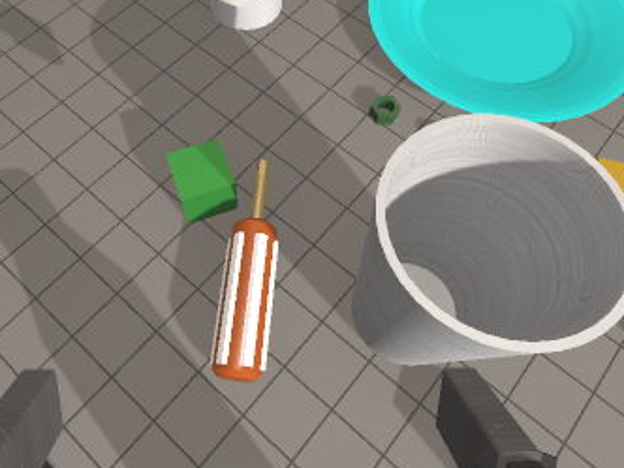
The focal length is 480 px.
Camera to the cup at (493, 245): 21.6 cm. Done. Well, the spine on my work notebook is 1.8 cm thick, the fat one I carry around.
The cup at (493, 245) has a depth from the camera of 21.6 cm.
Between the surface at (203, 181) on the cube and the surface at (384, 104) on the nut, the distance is 13 cm.
